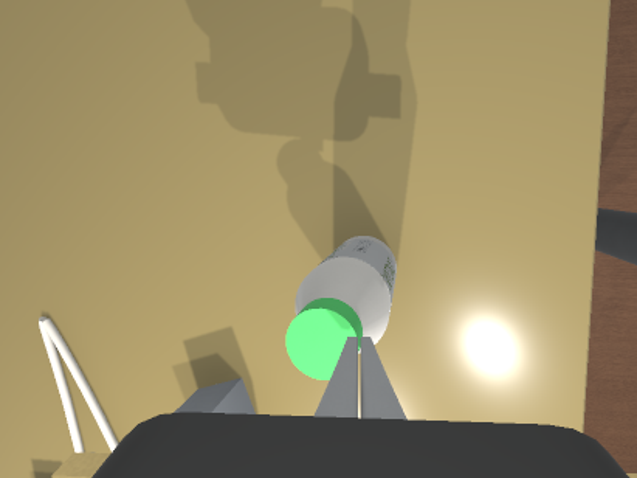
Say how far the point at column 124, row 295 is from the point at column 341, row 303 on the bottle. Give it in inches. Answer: 10
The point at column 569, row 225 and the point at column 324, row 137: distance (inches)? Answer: 7
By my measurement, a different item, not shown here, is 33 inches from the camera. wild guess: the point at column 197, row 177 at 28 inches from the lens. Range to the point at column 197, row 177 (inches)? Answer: 11
